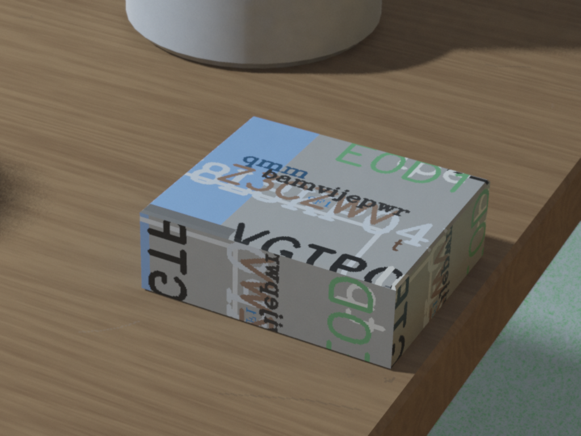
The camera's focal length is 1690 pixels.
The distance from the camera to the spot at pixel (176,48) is 65.3 cm.
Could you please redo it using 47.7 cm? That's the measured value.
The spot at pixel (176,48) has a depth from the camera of 47.7 cm.
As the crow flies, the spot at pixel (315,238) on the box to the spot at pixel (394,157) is 4.1 cm.
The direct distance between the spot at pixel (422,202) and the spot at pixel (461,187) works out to 1.2 cm.
